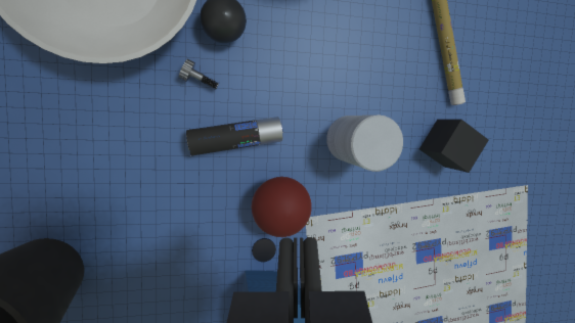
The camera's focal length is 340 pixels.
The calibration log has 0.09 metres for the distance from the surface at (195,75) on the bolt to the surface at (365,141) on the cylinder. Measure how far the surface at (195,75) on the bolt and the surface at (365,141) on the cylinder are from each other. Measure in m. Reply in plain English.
It comes to 0.09 metres.
